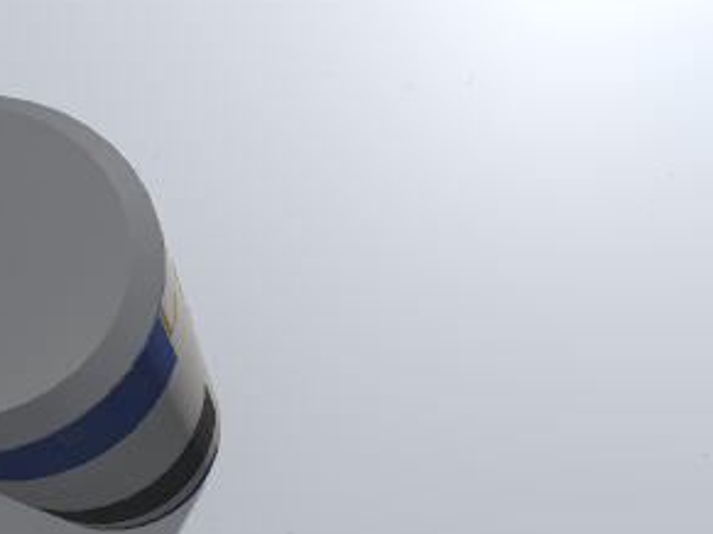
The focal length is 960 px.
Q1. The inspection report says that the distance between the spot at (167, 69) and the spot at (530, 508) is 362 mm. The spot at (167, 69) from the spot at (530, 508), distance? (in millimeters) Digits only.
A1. 362

